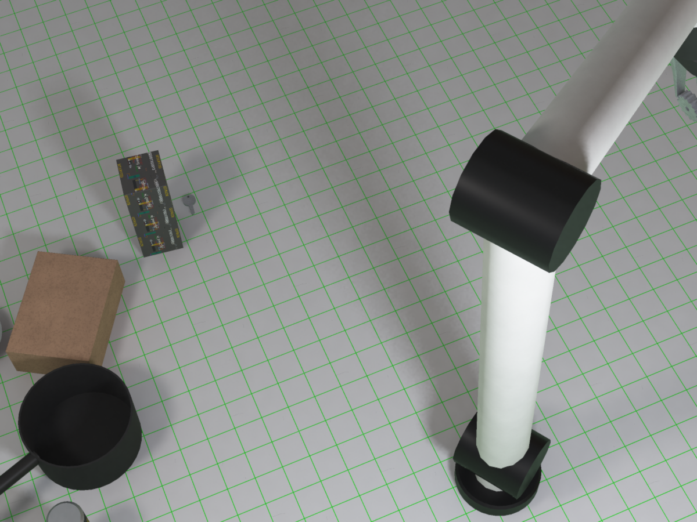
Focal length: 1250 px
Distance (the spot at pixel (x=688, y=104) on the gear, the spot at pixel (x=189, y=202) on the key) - 860 millimeters.
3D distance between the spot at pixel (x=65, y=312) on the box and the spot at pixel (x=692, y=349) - 993 millimeters.
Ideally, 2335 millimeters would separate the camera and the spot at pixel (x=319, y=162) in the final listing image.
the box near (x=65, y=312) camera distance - 1978 millimeters.
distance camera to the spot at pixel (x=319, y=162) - 2200 millimeters.
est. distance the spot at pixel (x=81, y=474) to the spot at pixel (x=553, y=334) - 765 millimeters.
